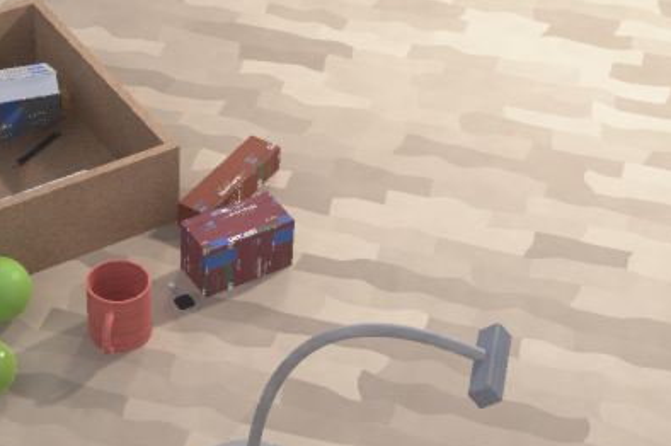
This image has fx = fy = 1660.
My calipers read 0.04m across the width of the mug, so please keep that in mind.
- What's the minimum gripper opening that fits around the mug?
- 0.04m
